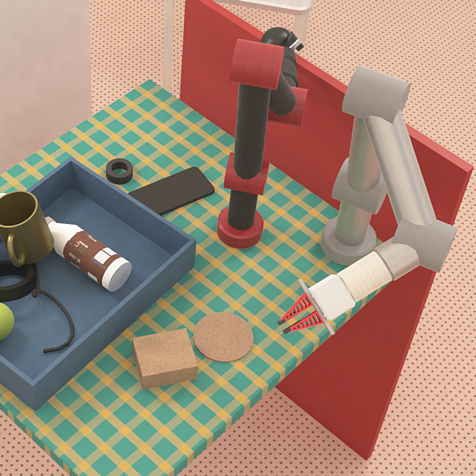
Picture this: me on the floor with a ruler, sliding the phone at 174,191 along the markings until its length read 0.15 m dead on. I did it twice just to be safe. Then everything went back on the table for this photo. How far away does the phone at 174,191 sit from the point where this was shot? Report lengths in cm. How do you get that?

True size = 15.0 cm (as stated)
Edge pixels: (143, 204), (207, 178)
Size in pixels = √((207 - 143)² + (204 - 178)²) = 69 px
Focal length ≈ 1100 px
Depth = focal length × true size / size in pixels = 1100 × 15.0 / 69 = 239.1 cm
